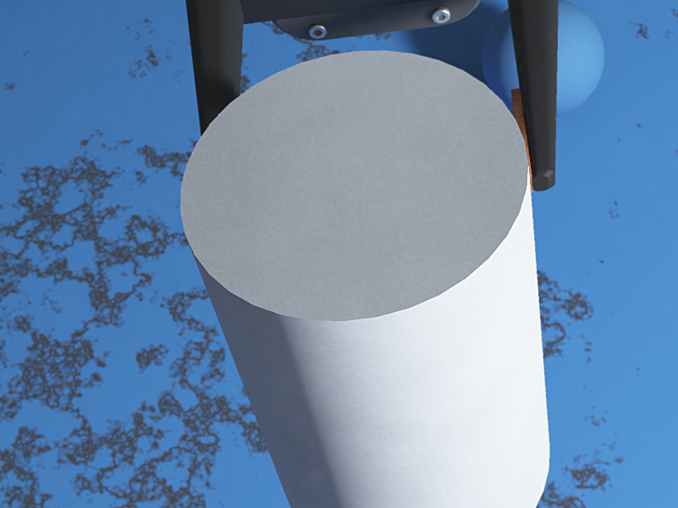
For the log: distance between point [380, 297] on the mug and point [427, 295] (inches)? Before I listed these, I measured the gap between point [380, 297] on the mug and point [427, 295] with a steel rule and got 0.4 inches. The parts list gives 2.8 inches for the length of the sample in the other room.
0.4 inches
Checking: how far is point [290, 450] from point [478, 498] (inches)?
approximately 2.1 inches
